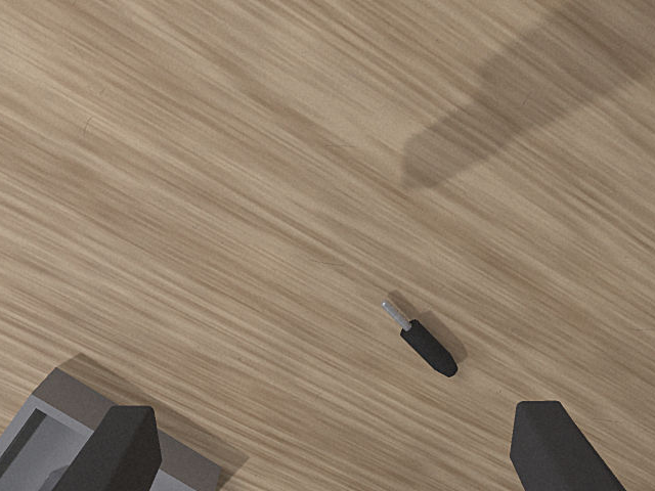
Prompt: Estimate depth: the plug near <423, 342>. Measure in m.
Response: ~0.218 m

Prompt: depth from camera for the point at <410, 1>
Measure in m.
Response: ~0.183 m

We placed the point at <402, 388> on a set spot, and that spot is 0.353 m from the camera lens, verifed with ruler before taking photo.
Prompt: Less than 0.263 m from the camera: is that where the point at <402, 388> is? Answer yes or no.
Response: no

